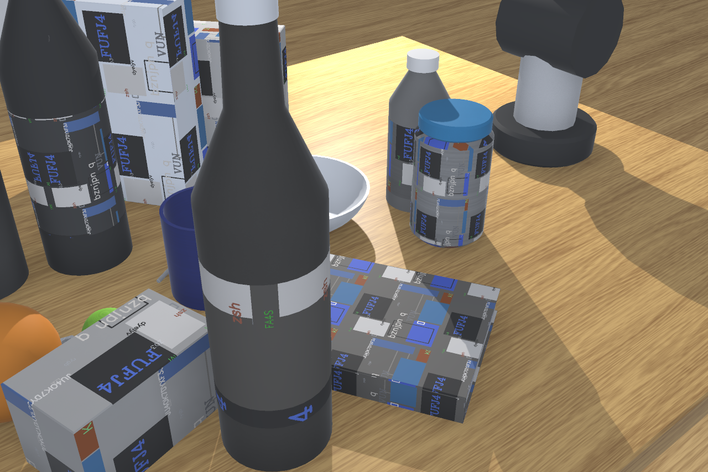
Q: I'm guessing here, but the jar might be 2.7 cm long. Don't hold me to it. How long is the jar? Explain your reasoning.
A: Depth ≈ 68.8 cm
Endpoints: (448, 248), (456, 99)
Size in pixels = sqrt((456 - 448)^2 + (248 - 99)^2) = 149 px
Focal length ≈ 750 px
True size = depth * size in pixels / focal length = 68.8 * 149 / 750 = 13.7 cm
